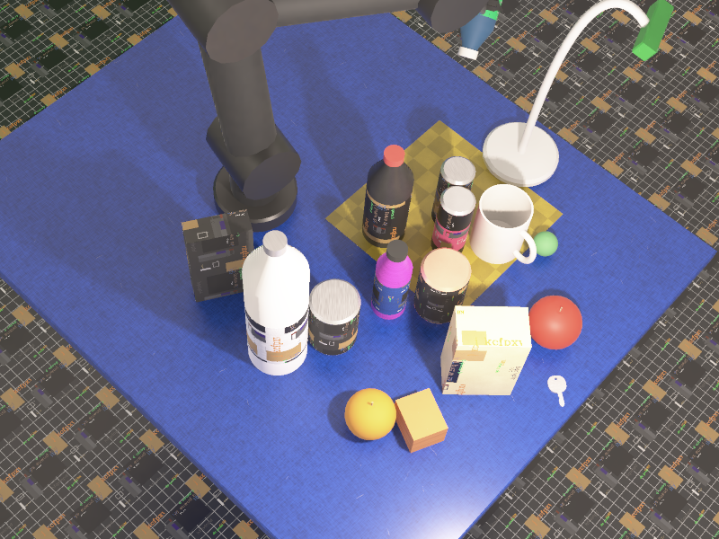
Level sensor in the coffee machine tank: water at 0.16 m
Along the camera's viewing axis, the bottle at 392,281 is 1.54 m out.
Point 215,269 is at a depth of 1.57 m.
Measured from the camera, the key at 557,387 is 1.6 m away.
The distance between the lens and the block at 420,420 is 1.51 m.
